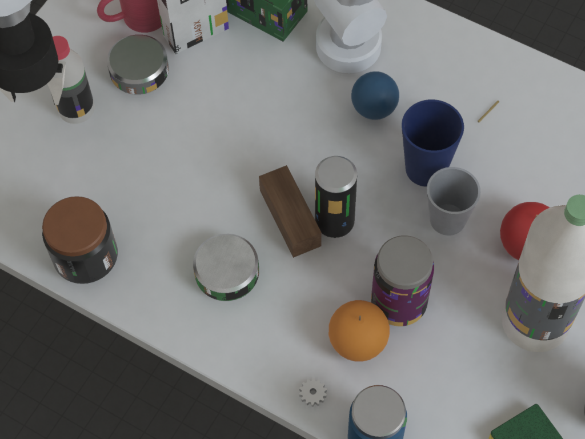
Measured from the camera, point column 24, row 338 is 2.37 meters away.
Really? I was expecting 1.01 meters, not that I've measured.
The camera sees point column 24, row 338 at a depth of 2.37 meters.
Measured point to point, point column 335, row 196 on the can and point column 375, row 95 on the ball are 0.2 meters apart.
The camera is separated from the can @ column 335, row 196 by 1.57 meters.
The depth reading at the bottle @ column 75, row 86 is 1.69 meters.
